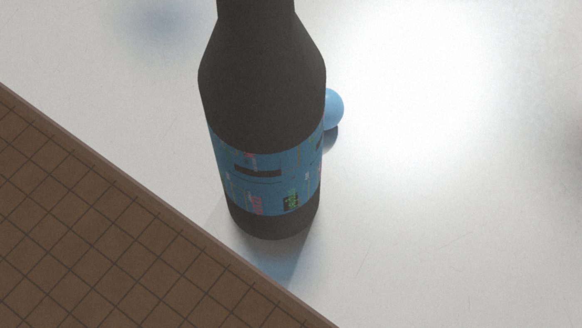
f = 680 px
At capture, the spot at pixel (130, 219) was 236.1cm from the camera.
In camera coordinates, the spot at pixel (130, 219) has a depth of 236.1cm.
